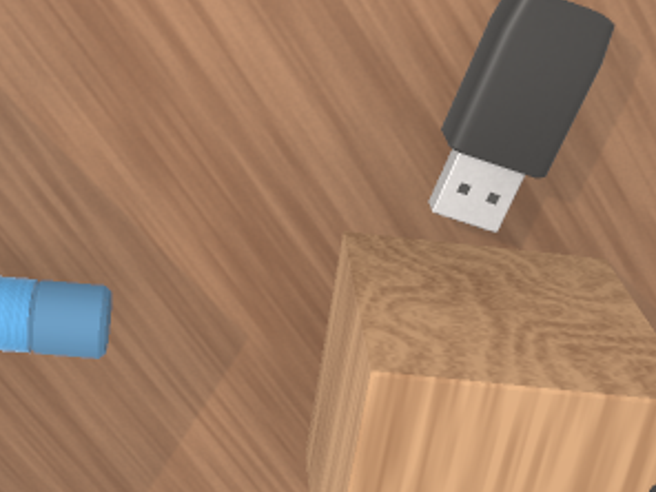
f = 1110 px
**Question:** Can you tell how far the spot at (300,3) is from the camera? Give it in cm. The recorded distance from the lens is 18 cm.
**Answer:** 18 cm.

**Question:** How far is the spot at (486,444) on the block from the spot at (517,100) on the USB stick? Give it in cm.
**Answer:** Roughly 5.5 cm.

